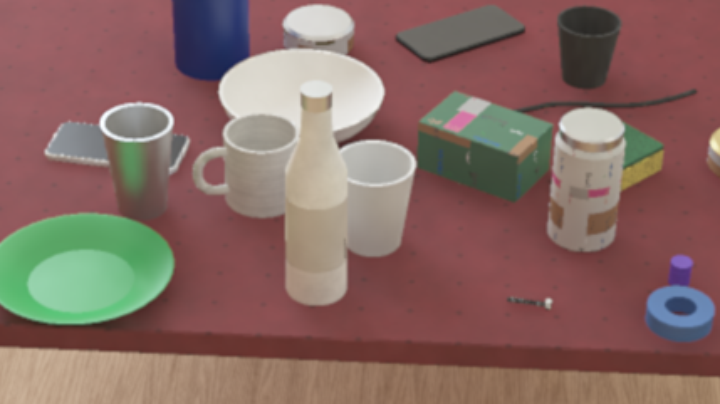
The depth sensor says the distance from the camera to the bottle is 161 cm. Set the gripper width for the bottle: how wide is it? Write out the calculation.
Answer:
Distance: about 161.0 cm, as given
Edges: (286, 192), (346, 192)
Apparent size = 346 - 286 = 60 px
Focal length: about 1860 px
Physical size = distance * apparent size / focal length = 161.0 * 60 / 1860 = 5.2 cm
